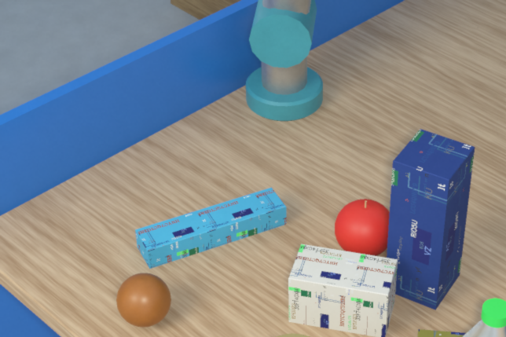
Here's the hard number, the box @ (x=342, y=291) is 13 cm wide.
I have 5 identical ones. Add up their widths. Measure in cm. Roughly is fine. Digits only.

65

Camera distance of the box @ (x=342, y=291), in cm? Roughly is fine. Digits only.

136

